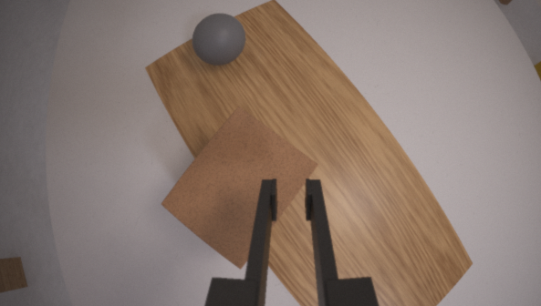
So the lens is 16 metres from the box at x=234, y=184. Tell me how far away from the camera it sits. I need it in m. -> 16 metres can't be right. It looks like about 0.185 metres.
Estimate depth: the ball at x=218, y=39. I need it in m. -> About 0.261 metres
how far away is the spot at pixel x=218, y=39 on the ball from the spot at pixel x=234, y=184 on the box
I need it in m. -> About 0.171 metres
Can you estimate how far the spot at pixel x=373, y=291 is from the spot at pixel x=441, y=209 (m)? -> About 0.29 metres
